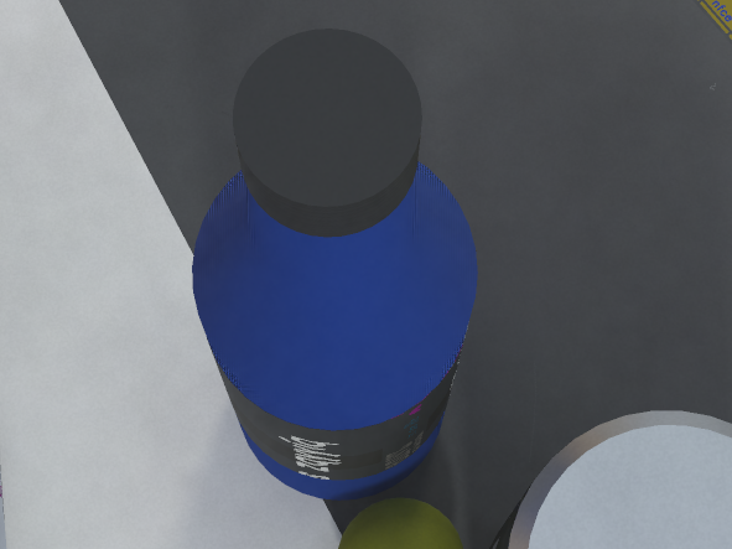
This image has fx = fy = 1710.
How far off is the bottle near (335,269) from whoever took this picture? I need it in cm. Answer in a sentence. Seen from the camera, the bottle near (335,269) lies at a depth of 30.2cm.
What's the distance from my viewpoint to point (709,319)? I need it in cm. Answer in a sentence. Point (709,319) has a depth from the camera of 50cm.
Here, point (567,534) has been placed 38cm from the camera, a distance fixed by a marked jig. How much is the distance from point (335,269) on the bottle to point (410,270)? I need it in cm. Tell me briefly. Straight-line distance, point (335,269) on the bottle to point (410,270): 2.7cm.
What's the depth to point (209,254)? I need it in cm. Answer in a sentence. Measured from the camera, point (209,254) is 35.2cm away.
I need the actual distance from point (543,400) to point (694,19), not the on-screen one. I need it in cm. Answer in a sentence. The Euclidean distance from point (543,400) to point (694,19) measures 13.1cm.
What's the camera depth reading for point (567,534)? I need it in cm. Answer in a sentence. The z-distance from the camera to point (567,534) is 38cm.
